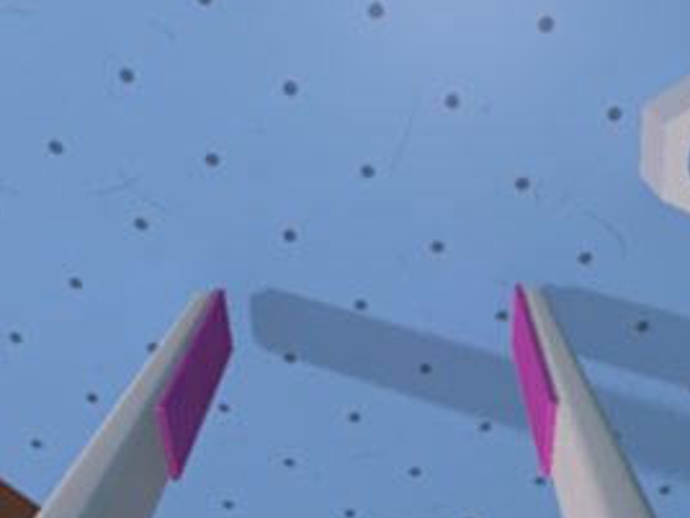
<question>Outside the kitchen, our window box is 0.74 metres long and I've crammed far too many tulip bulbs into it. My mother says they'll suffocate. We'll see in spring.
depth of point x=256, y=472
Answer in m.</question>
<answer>0.175</answer>
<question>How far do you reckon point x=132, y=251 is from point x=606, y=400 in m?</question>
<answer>0.116</answer>
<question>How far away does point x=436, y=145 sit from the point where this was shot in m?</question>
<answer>0.127</answer>
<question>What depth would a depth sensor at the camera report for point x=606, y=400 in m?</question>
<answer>0.152</answer>
